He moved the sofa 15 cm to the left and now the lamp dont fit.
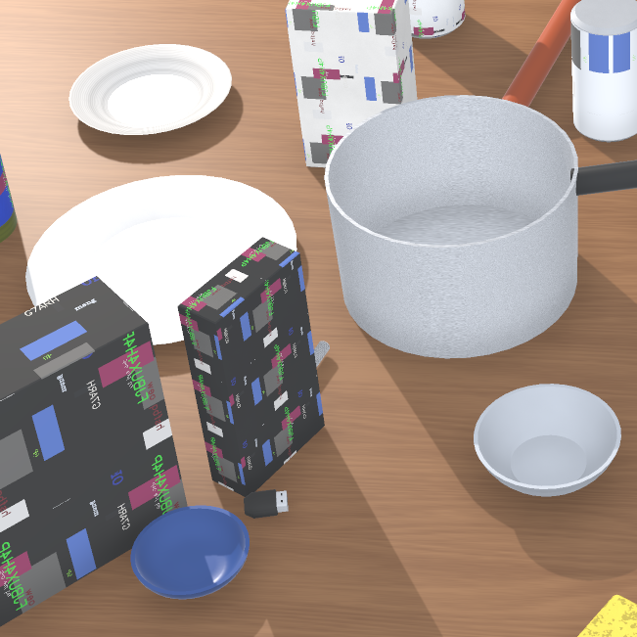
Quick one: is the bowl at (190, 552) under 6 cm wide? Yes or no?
no
